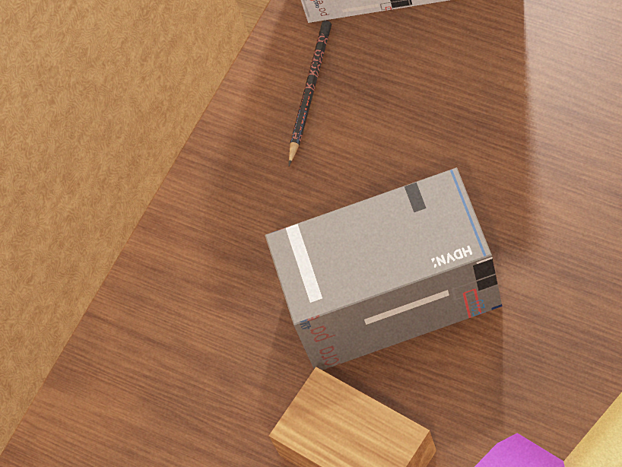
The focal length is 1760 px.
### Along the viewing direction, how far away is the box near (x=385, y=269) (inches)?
43 in.

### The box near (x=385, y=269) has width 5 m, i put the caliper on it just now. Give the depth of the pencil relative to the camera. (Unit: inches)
49 in.

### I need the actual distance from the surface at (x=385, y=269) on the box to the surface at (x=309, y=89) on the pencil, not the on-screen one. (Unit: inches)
8 in.

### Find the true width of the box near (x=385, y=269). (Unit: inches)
It looks closer to 5 in, so I'd double-check that 5 m.

